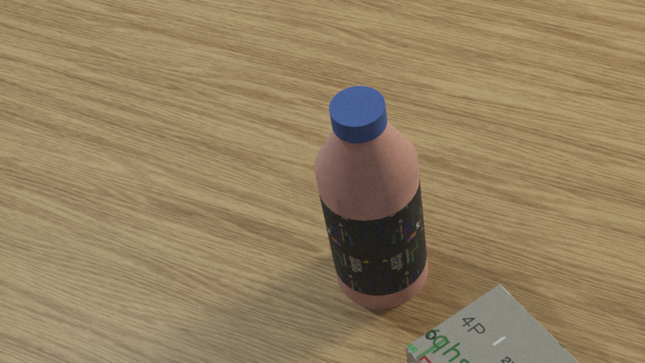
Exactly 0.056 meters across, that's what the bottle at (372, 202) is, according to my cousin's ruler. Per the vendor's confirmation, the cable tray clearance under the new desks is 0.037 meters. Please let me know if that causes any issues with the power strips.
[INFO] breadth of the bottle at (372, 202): 0.056 meters.
